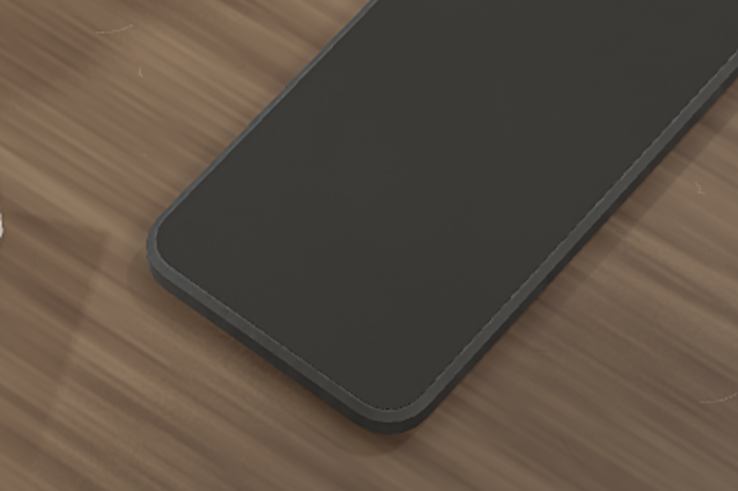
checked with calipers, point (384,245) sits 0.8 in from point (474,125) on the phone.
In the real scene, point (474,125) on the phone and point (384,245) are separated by 0.8 in, point to point.
